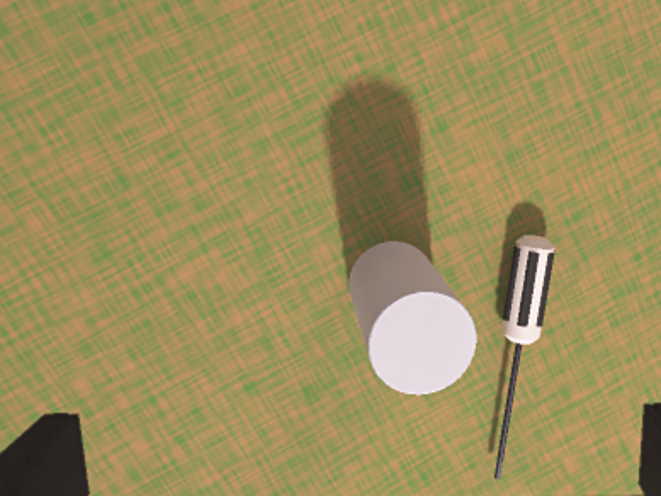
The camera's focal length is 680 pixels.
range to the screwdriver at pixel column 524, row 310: 32.3 centimetres.
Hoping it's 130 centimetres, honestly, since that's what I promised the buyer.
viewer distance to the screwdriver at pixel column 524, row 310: 32.3 centimetres.
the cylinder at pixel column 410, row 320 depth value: 26 centimetres.
